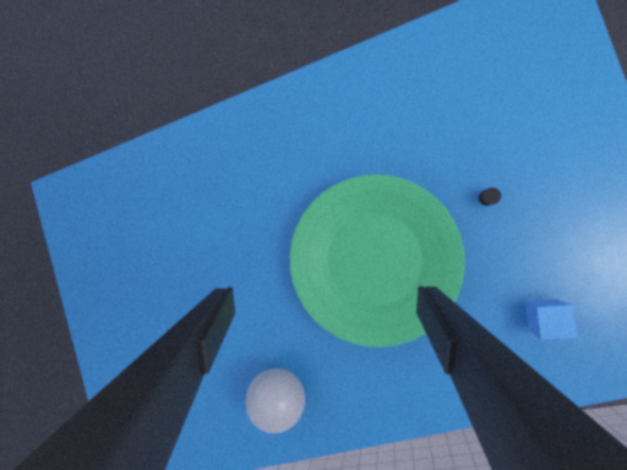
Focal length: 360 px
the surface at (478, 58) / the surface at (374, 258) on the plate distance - 212 mm
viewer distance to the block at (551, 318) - 299 mm
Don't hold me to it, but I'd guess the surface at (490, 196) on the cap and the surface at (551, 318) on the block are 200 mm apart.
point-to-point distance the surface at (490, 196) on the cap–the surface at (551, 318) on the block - 114 mm
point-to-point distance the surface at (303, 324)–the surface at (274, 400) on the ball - 78 mm
